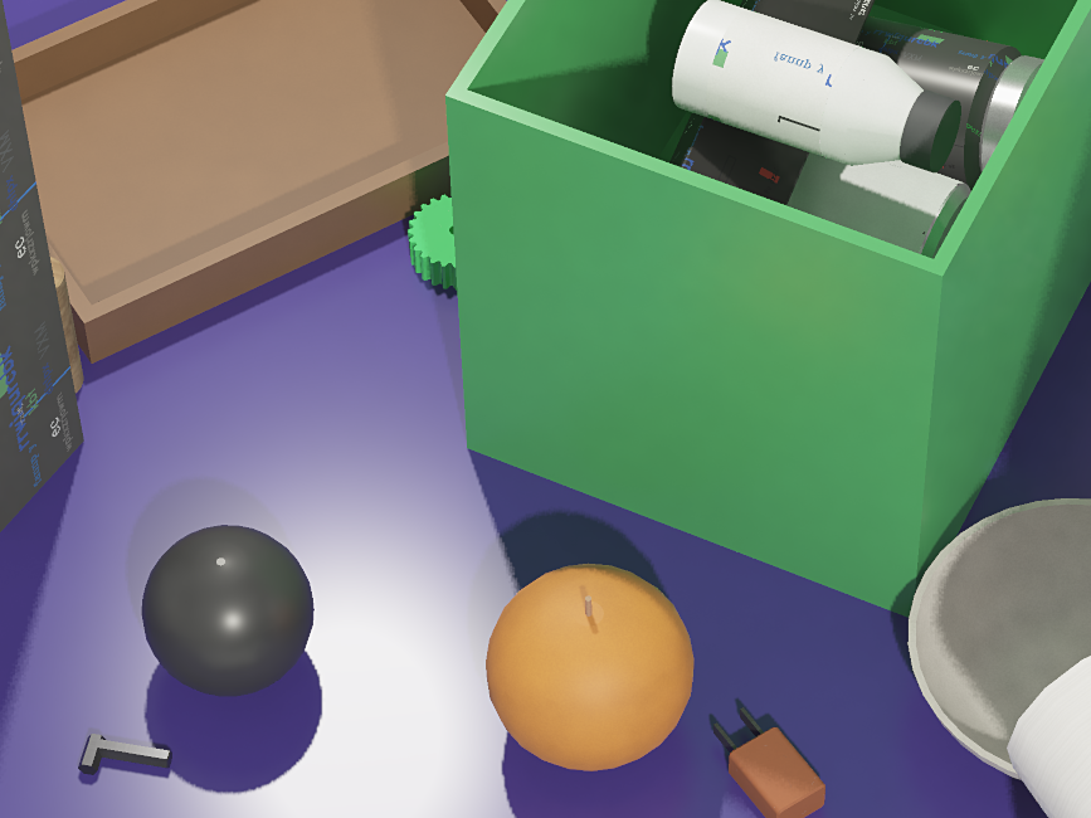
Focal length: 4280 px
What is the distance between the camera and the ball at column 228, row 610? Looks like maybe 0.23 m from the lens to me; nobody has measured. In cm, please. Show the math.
True span ≈ 6.6 cm
Opposite edges: (167, 670), (288, 550)
Span in the image = √((288 - 167)² + (670 - 550)²) = 170 px
Distance = focal length · true span / span in the image = 4280 · 6.6 / 170 = 166.2 cm
